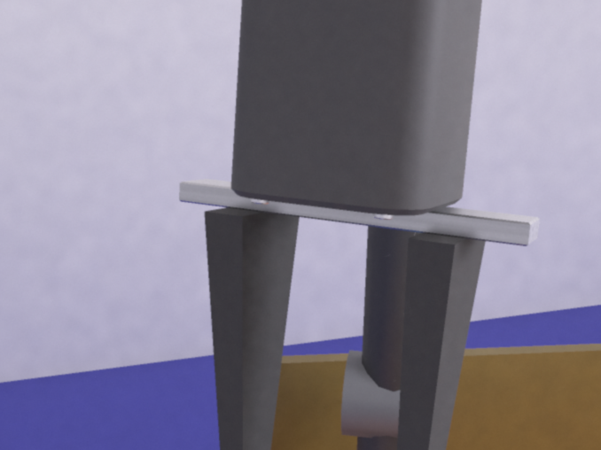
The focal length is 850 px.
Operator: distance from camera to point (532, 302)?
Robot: 3852 mm
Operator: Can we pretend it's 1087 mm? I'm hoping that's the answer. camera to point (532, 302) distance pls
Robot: 3852 mm
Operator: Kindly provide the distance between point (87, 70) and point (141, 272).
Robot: 742 mm
